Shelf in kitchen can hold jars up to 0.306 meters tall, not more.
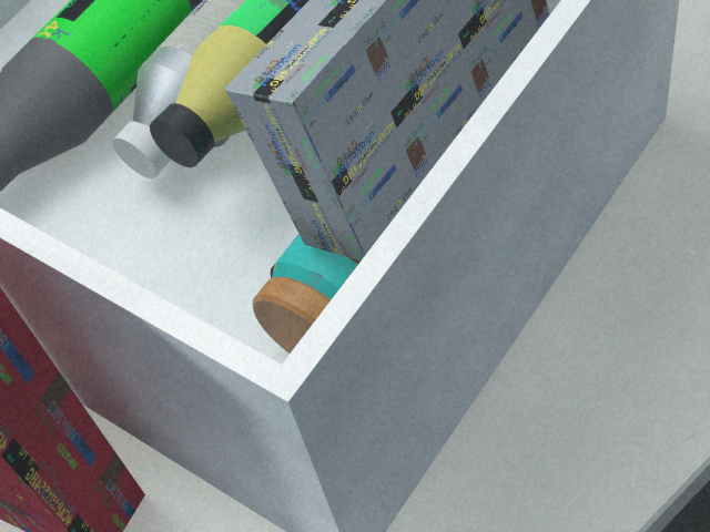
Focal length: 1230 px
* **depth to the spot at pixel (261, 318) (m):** 0.59
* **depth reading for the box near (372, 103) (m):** 0.52
